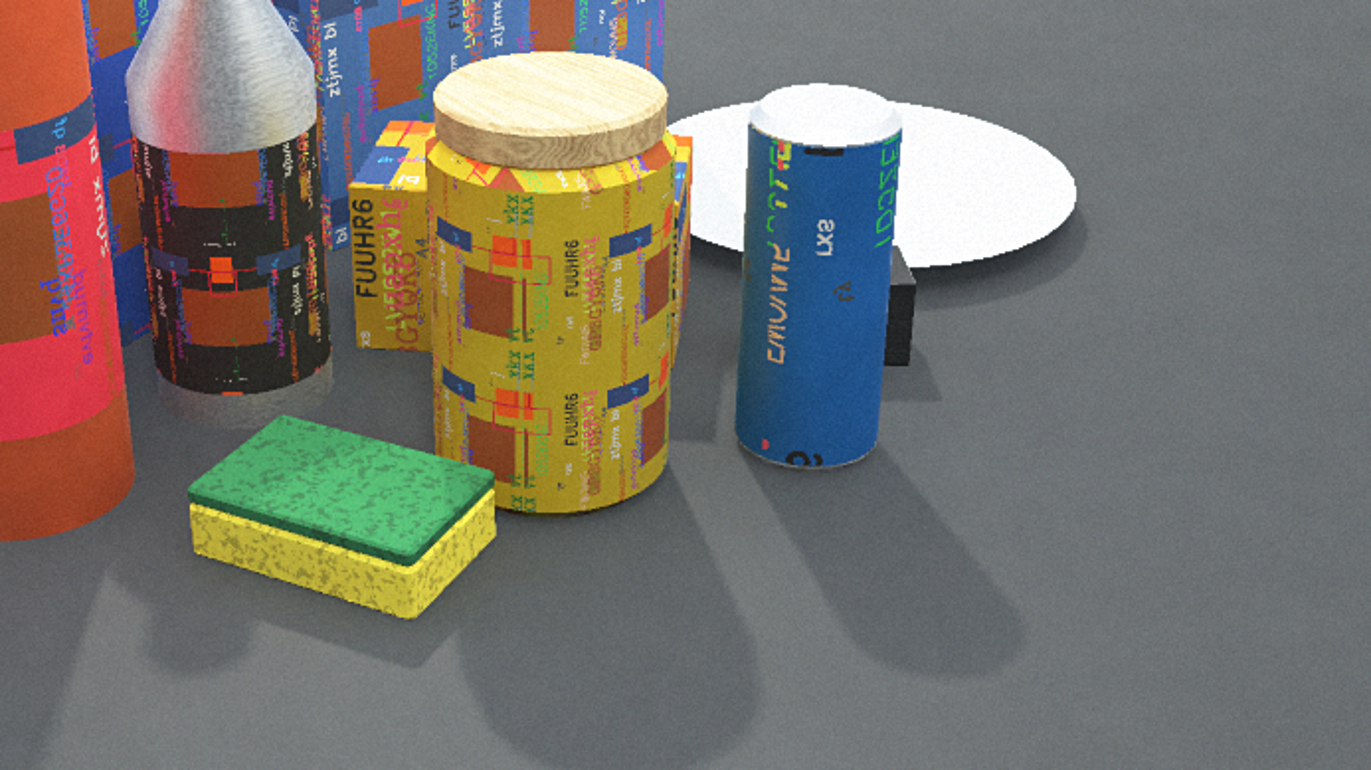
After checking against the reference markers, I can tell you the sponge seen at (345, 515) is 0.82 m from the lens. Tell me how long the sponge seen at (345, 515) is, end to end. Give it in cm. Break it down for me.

Depth ≈ 82.0 cm (your figure)
Opposite edges: (201, 478), (476, 552)
Size in the image = √((476 - 201)² + (552 - 478)²) = 285 px
Focal length ≈ 1920 px
Actual size = depth · size in the image / focal length = 82.0 · 285 / 1920 = 12.2 cm
